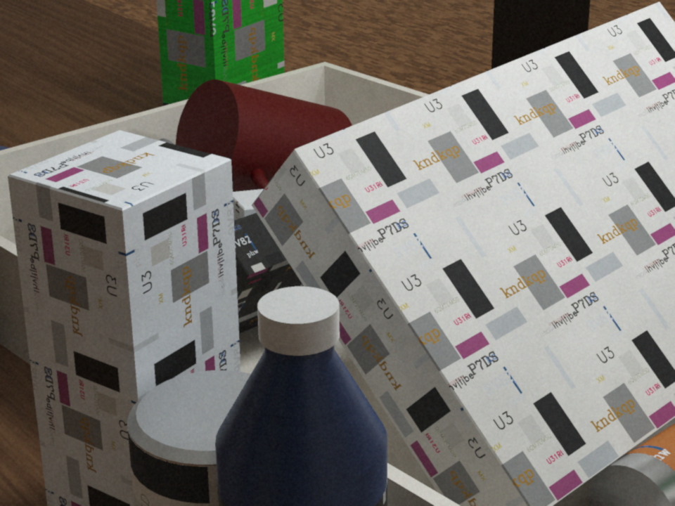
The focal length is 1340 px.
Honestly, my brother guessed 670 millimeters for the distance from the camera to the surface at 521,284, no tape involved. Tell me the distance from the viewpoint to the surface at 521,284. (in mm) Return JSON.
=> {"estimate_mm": 673}
